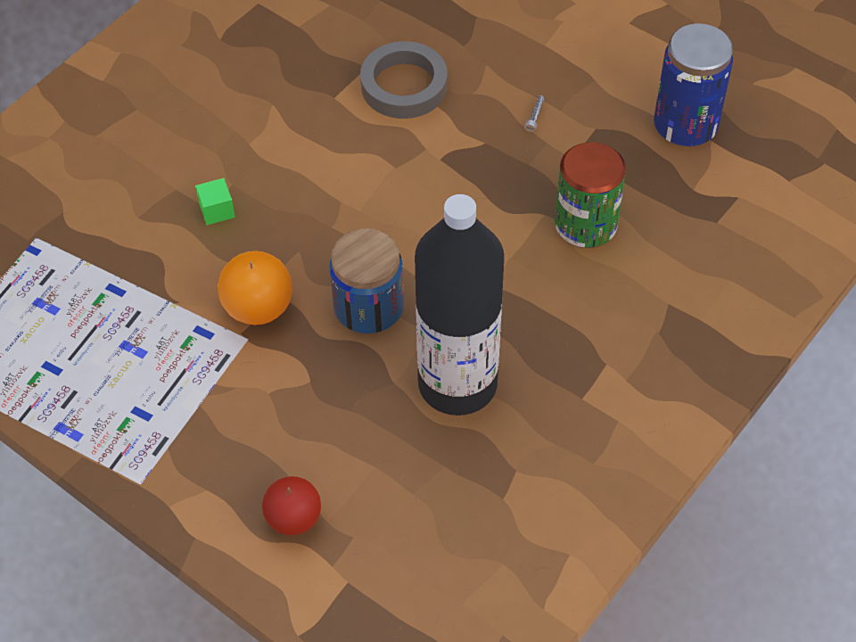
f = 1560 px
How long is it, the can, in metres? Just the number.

0.12

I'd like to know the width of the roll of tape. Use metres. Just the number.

0.11

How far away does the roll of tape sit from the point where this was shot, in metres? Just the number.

1.92

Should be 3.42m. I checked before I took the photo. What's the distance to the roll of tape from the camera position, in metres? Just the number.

3.42

